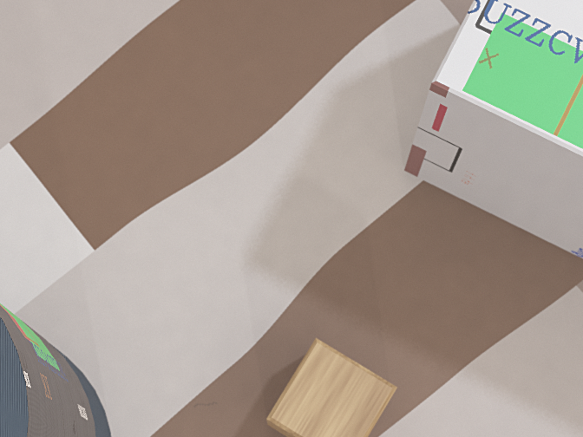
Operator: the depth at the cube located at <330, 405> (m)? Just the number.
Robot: 0.431
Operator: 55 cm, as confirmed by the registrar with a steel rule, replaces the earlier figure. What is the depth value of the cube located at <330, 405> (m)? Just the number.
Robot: 0.55
